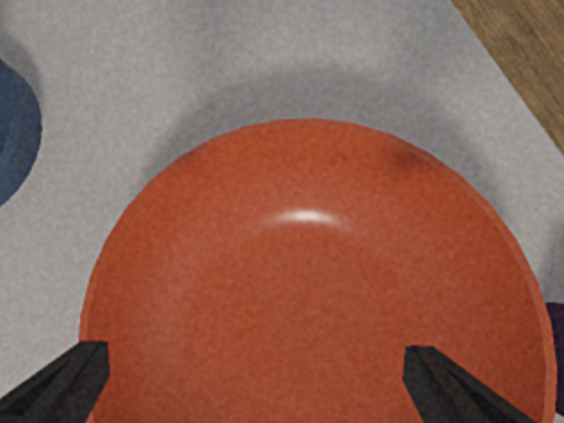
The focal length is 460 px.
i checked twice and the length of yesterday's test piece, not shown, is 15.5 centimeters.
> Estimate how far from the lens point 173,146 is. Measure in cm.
21.2 centimeters
